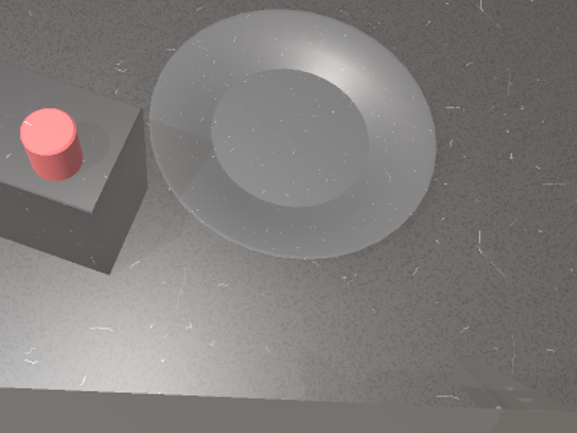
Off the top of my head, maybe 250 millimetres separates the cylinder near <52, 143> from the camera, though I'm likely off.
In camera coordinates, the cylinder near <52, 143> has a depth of 268 millimetres.
